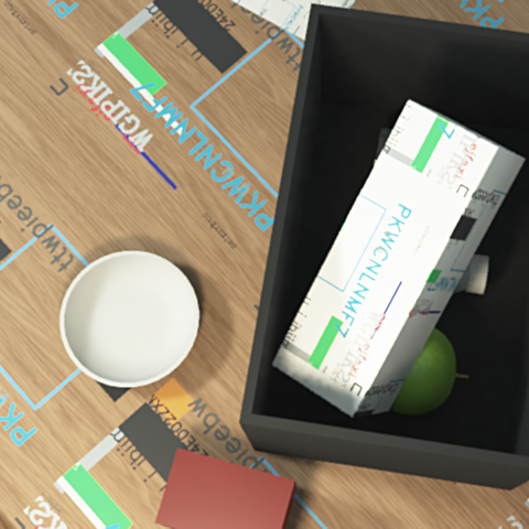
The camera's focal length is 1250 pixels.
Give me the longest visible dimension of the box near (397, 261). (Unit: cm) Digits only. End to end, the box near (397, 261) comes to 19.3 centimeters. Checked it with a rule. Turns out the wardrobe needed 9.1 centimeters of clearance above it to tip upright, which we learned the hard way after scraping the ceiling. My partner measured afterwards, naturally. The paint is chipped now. 19.3
